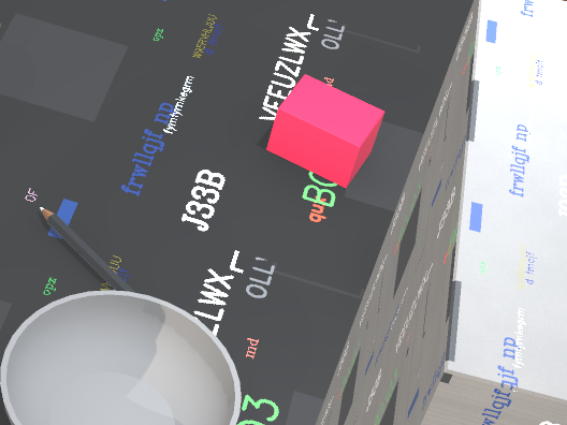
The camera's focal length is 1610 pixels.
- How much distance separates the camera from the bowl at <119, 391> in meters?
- 0.826 metres
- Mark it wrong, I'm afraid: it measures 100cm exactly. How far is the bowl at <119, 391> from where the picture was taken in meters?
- 1 metre
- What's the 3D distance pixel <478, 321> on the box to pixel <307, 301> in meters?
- 0.502 metres
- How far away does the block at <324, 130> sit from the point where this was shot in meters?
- 1.153 metres
